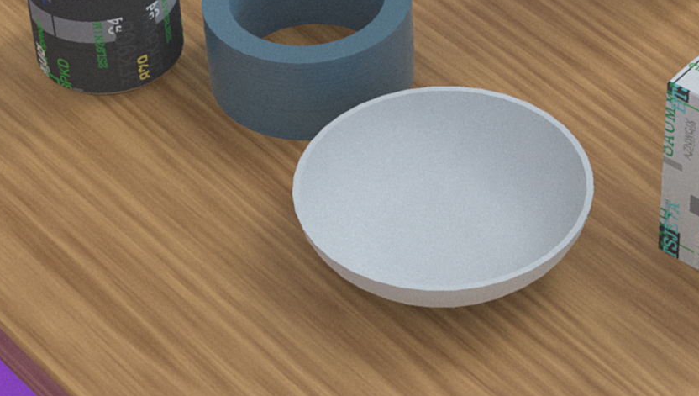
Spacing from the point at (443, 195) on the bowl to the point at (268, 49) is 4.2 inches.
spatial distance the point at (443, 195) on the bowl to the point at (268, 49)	4.2 inches
